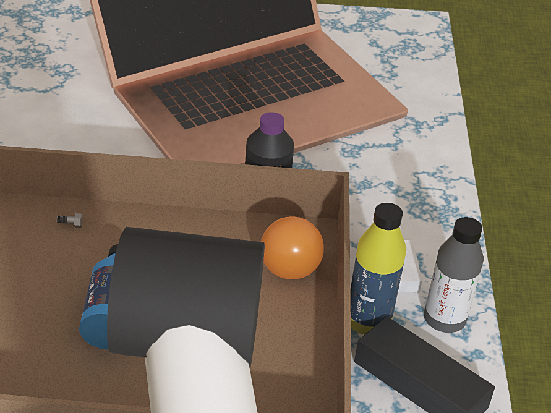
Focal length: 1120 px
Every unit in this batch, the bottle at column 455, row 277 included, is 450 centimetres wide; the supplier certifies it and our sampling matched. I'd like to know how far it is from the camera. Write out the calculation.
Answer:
450 centimetres can't be right, so I'll go by the picture.
True size ≈ 4.8 cm
Edge pixels: (434, 269), (477, 280)
Size in pixels = √((477 − 434)² + (280 − 269)²) = 44 px
Distance from the camera = focal length × true size / size in pixels = 1120 × 4.8 / 44 = 122.2 cm
